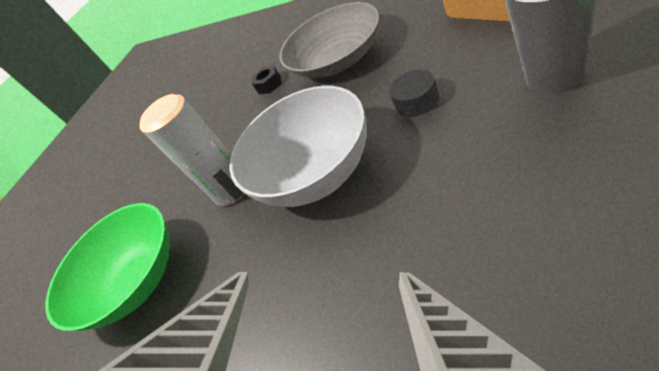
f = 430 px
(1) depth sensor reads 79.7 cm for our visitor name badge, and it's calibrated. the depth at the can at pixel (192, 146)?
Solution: The depth is 43.6 cm.
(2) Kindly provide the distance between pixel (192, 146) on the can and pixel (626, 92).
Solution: They're about 41 cm apart.
